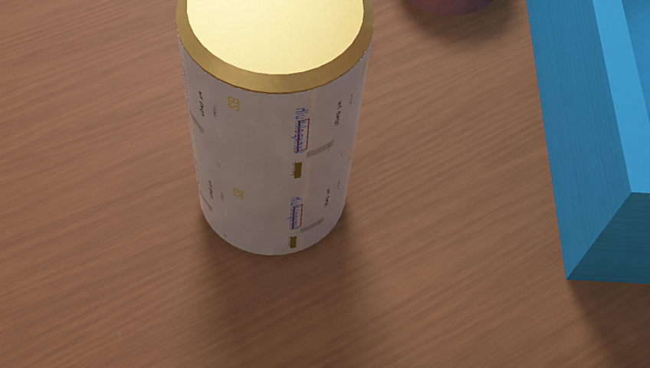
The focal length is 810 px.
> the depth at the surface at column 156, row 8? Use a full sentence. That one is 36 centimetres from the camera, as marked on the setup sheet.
The range from the camera to the surface at column 156, row 8 is 36 centimetres.
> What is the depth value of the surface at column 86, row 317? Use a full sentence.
The camera is separated from the surface at column 86, row 317 by 28 centimetres.
